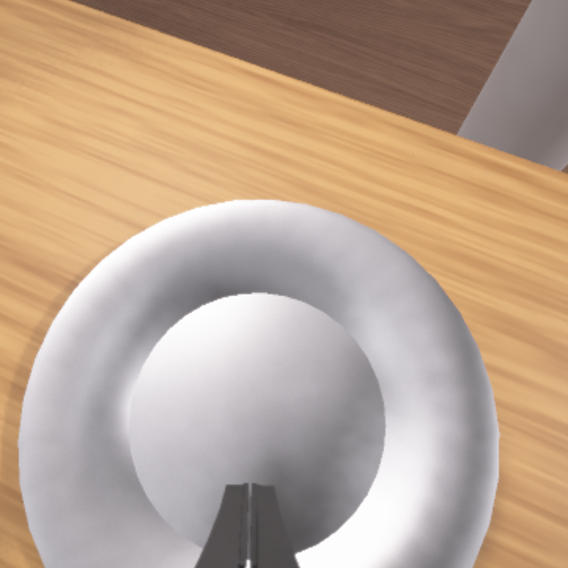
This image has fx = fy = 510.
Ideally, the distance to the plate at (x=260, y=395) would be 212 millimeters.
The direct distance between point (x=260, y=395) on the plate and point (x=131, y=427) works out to 55 millimeters.
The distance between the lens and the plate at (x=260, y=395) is 213 millimeters.
